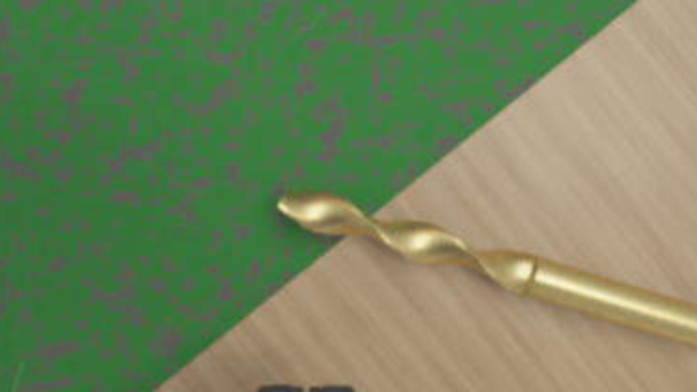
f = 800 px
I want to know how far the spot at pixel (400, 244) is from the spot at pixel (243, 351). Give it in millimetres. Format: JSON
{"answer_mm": 36}

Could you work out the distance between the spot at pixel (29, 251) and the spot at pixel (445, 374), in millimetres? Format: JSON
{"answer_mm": 80}

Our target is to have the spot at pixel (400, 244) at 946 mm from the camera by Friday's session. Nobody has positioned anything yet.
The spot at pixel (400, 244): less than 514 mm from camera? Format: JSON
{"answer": true}

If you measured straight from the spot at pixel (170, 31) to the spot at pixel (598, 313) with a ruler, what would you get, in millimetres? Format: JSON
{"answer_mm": 93}

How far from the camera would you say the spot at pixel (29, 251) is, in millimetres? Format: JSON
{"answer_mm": 148}

